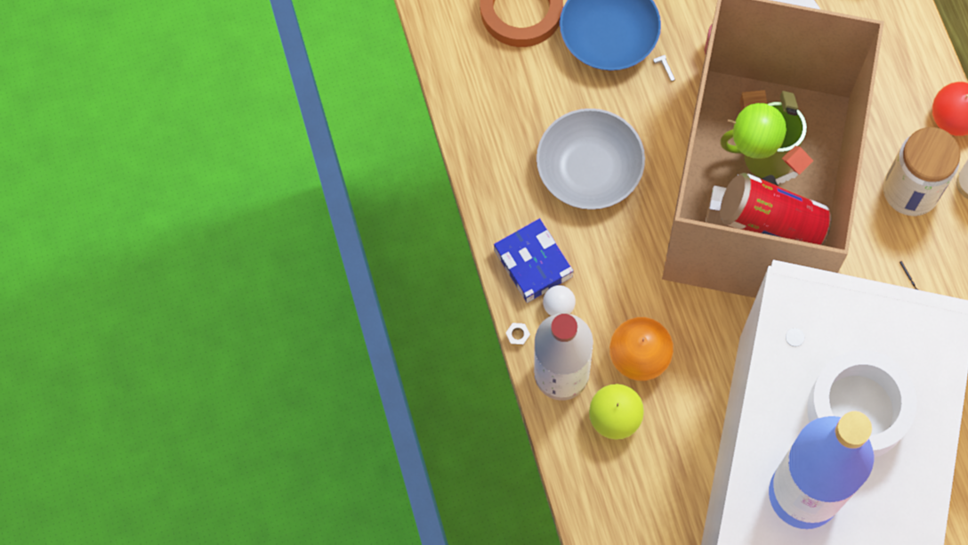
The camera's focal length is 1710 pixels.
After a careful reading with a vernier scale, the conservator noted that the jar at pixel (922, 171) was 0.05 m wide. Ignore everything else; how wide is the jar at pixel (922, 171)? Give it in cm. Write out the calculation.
Actual size = 5.0 cm (from the question)
Answer: 5.0 cm
